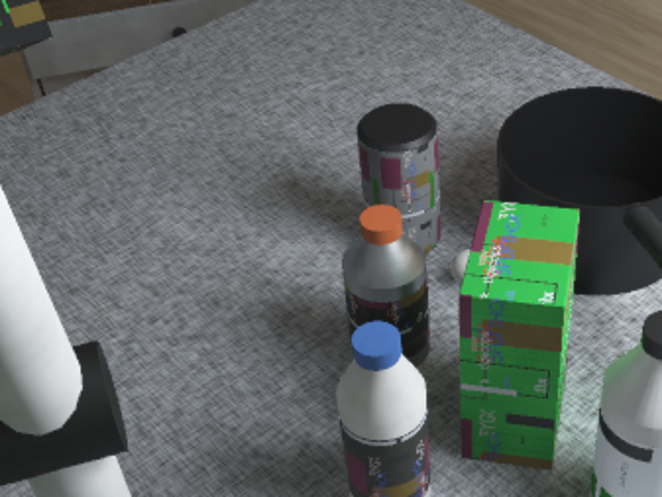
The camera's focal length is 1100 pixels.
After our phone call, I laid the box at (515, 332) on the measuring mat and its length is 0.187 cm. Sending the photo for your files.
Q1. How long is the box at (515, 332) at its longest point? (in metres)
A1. 0.187 cm can't be right. It looks like about 0.187 metres.

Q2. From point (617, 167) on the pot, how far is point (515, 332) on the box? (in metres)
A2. ~0.372 metres

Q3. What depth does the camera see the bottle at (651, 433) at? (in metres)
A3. ~0.669 metres

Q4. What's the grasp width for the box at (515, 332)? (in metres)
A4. ~0.07 metres

